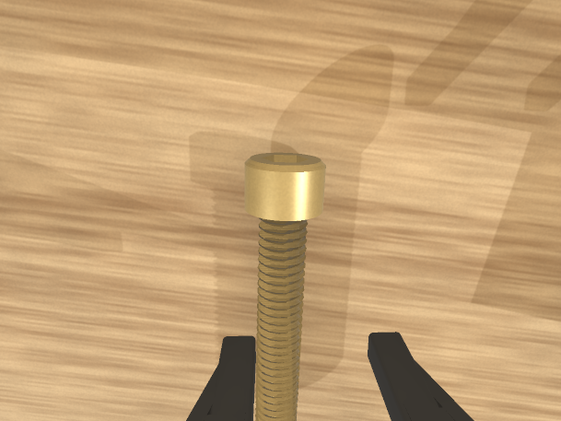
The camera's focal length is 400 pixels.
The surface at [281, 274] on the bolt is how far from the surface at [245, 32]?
7.6 centimetres.
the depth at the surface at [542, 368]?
15.7 centimetres.
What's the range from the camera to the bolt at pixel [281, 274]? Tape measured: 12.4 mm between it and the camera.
12.4 mm can't be right. It looks like about 12.4 centimetres.
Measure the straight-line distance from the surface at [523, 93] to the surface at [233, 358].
11.9 centimetres.
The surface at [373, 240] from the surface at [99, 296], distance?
10.4 centimetres.
